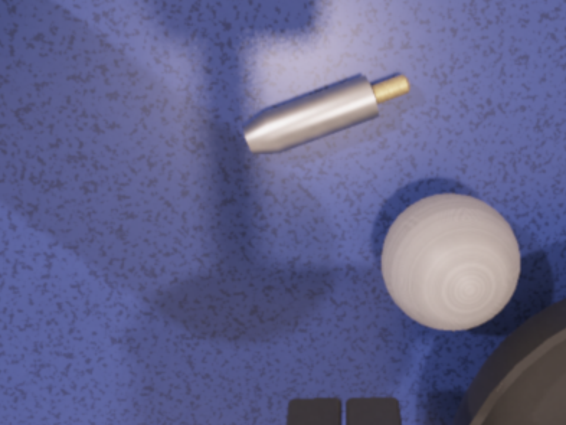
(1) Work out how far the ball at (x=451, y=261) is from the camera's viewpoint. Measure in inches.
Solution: about 6 inches
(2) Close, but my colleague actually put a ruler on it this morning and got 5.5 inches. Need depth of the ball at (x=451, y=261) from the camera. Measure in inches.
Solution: 5.5 inches
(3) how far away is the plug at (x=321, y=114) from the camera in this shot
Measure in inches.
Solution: about 6 inches
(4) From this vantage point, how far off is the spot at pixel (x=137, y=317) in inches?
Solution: about 7.1 inches
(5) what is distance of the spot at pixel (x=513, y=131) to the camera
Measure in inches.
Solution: about 6.5 inches
